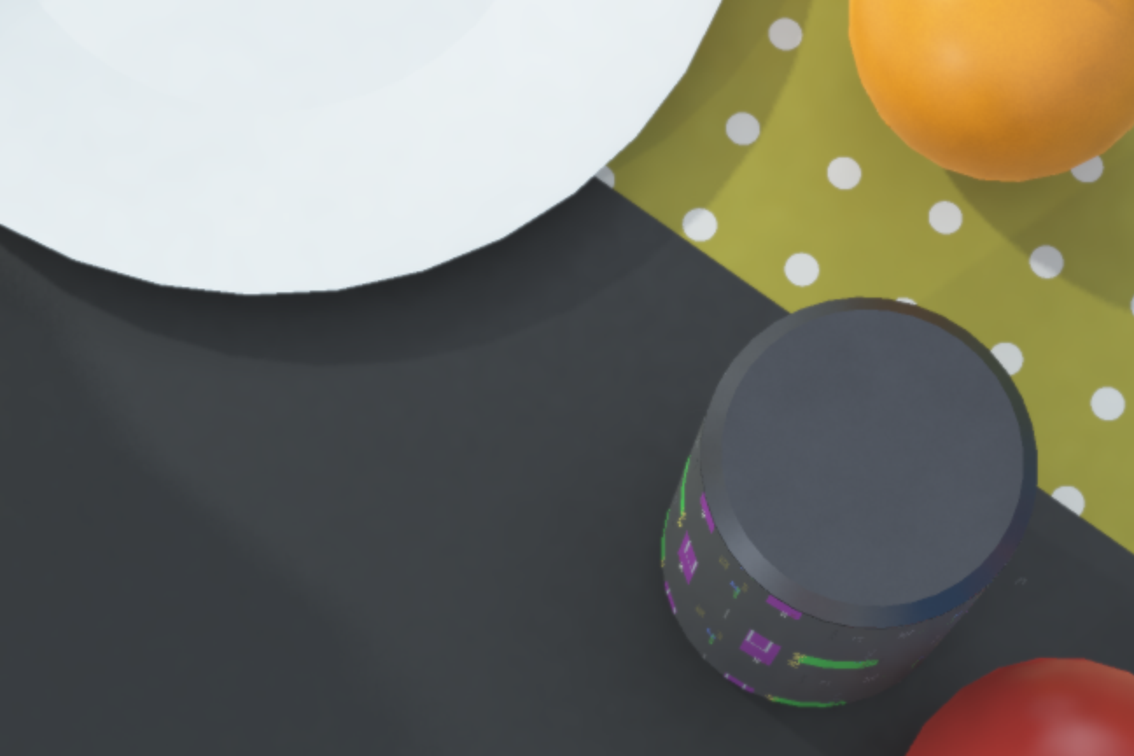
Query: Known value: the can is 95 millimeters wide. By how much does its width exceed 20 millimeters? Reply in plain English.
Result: Going by the figure you gave, it's 75 millimeters.
